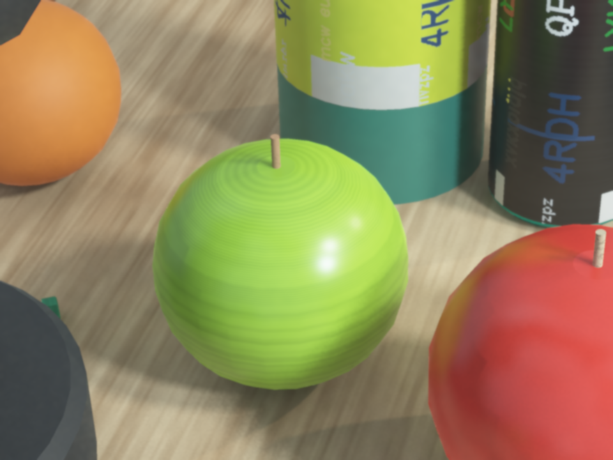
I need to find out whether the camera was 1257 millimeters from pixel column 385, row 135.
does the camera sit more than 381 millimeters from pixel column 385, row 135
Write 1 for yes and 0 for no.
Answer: 1
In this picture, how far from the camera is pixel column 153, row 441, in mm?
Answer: 450
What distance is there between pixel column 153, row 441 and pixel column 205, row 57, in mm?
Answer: 223
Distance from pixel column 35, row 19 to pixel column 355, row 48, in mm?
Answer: 113
